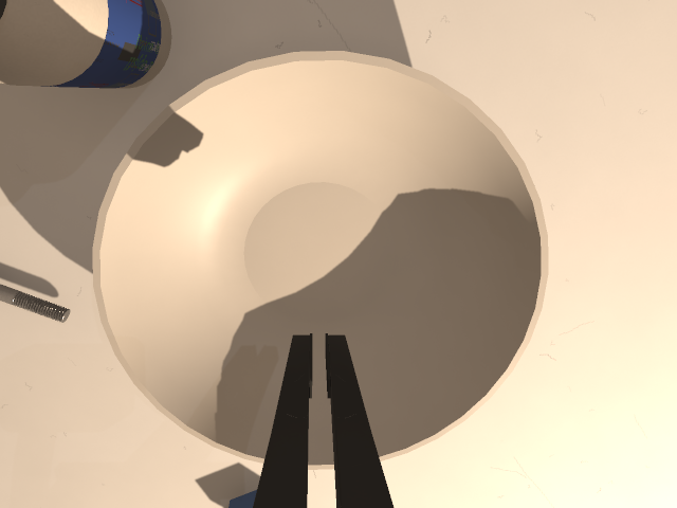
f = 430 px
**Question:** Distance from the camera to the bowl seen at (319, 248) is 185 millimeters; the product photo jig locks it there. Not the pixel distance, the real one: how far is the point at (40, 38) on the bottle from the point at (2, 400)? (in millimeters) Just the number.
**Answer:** 192

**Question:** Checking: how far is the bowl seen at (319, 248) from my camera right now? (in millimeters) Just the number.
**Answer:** 185

